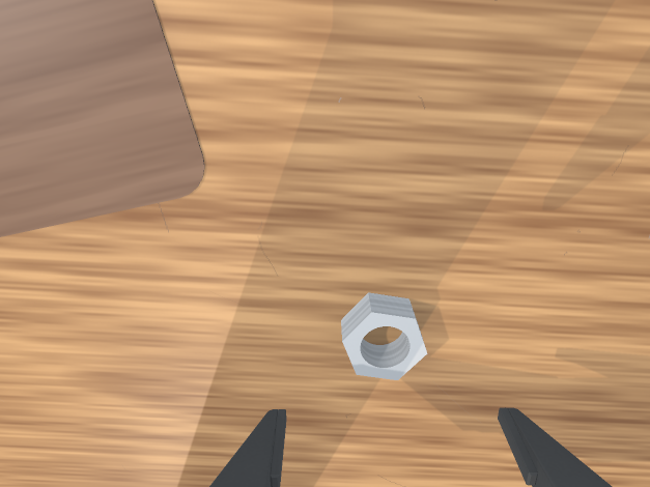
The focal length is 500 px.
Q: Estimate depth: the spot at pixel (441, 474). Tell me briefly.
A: Somewhere near 21.1 cm.
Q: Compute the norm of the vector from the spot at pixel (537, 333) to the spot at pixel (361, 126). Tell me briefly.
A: Straight line: 10 cm.
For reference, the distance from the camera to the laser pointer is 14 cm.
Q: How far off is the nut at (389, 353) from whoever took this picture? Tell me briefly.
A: The camera is 17.9 cm from the nut at (389, 353).
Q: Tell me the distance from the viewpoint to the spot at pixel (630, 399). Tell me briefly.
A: Somewhere near 19.6 cm.
